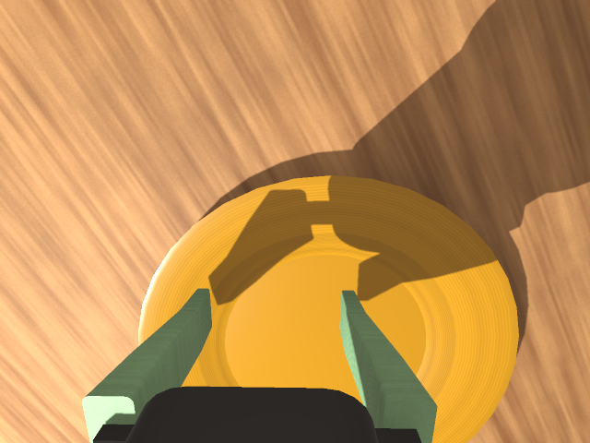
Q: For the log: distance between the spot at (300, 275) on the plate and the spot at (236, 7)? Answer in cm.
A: ~12.1 cm
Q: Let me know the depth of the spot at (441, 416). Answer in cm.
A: ~18.7 cm
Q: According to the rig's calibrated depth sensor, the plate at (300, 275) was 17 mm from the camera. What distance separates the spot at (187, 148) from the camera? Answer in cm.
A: ~15.6 cm
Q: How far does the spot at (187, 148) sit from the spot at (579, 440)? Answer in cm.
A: ~28.2 cm
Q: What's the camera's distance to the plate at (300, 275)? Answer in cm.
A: It looks closer to 17 cm, so I'd double-check that 17 mm.
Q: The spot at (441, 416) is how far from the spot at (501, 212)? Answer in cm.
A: ~11.5 cm
